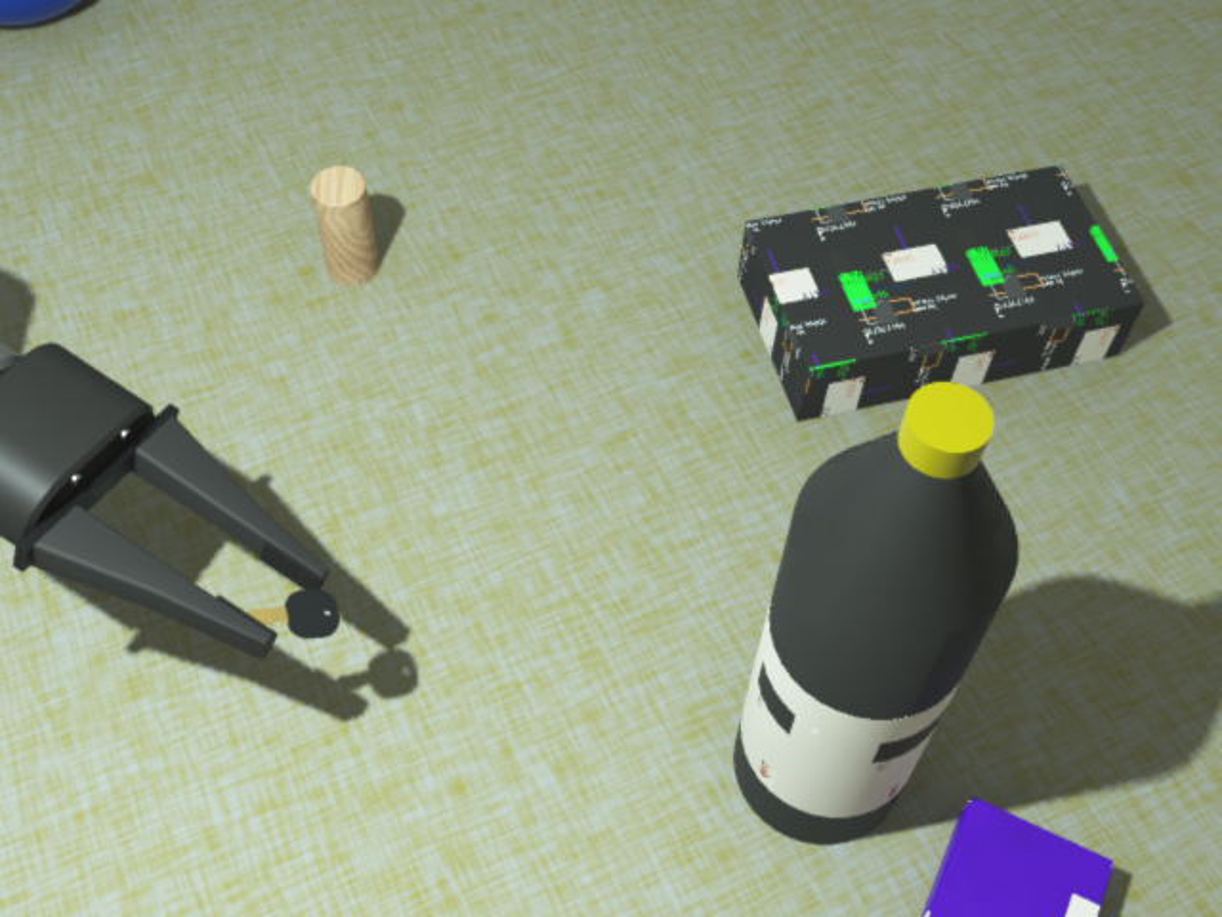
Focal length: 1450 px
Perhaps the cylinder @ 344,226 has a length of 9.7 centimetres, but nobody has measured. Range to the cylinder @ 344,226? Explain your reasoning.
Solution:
Real size ~ 7.9 cm
Edges: (335, 166), (354, 285)
Apparent size = sqrt((354 - 335)**2 + (285 - 166)**2) = 121 px
Depth = focal length * real size / apparent size = 1450 * 7.9 / 121 = 94.7 cm
